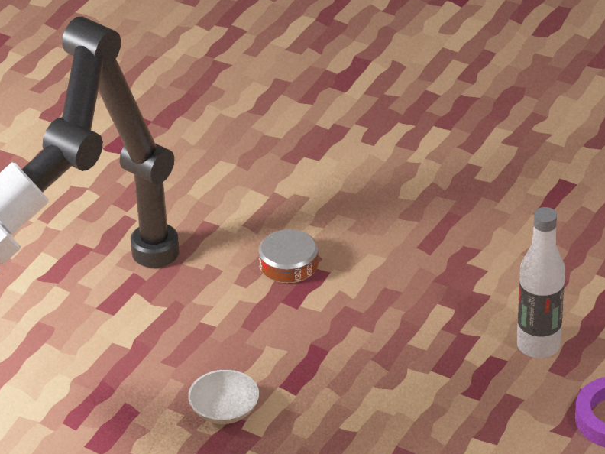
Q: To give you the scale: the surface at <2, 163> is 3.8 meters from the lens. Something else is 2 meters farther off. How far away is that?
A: 5.8 meters
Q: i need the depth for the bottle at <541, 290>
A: 3.33 meters
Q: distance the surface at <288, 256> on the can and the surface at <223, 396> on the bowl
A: 0.28 meters
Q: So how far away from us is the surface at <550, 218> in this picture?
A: 3.27 meters
